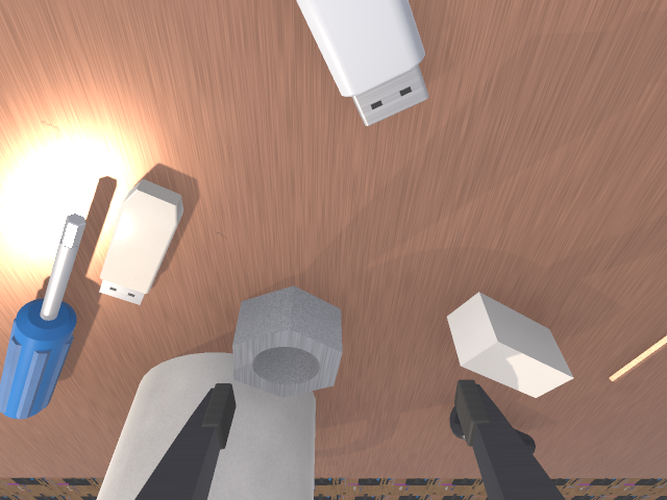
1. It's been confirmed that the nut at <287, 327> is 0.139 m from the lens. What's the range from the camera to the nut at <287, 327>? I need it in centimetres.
13.9 cm
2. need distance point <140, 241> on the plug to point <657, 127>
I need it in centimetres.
15.2 cm
